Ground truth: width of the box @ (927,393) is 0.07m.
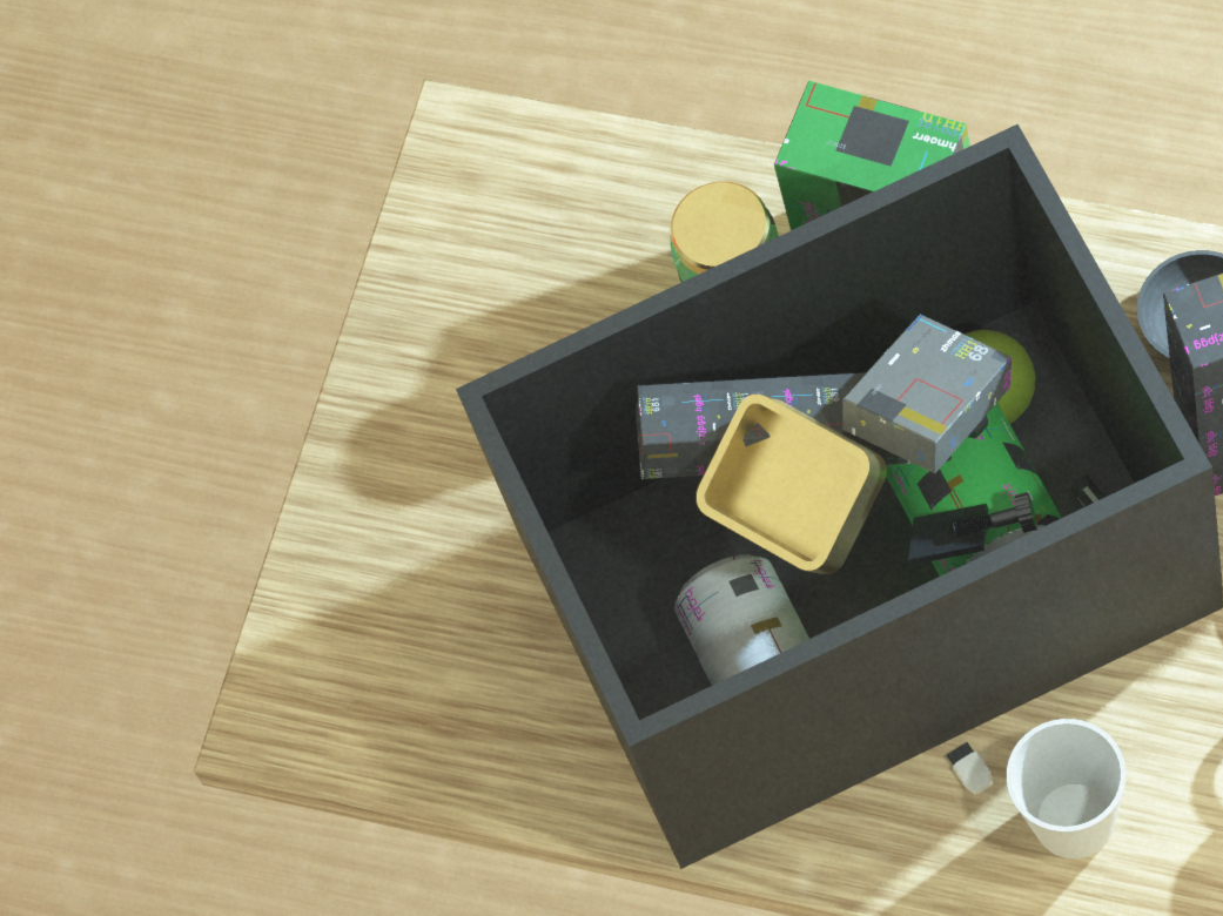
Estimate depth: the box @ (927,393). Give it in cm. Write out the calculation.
True size ≈ 7.0 cm (from the question)
Opposite edges: (879, 447), (973, 340)
Apparent size = √((973 - 879)² + (447 - 340)²) = 142 px
Focal length ≈ 4670 px
Distance from the camera = focal length × true size / apparent size = 4670 × 7.0 / 142 = 230.2 cm
